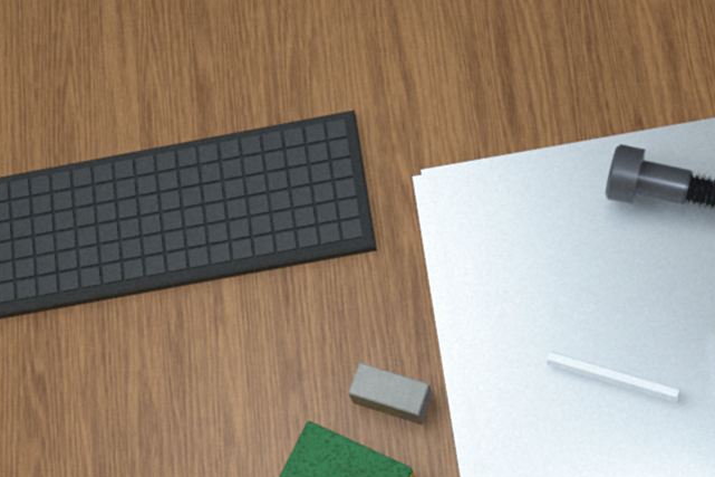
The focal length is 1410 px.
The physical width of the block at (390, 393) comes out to 3.3 centimetres.
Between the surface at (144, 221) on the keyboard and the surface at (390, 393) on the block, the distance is 27.2 centimetres.
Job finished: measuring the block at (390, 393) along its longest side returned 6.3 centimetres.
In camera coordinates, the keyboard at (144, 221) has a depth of 121 centimetres.
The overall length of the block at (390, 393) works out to 6.3 centimetres.
